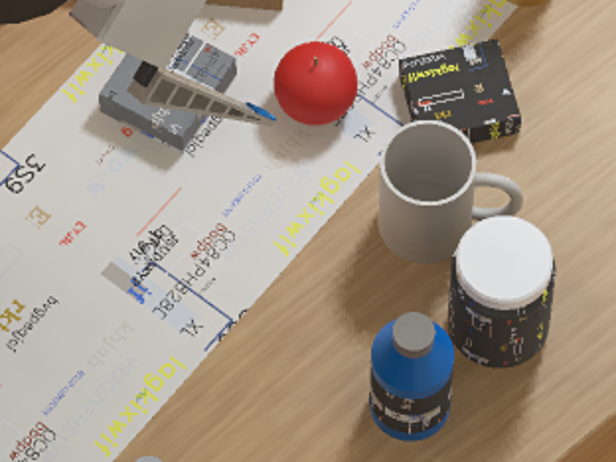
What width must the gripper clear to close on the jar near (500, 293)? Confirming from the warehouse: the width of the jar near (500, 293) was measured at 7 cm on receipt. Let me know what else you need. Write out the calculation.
Real size: about 7.0 cm (from the question)
There's nothing to calculate: the width is 7.0 cm.
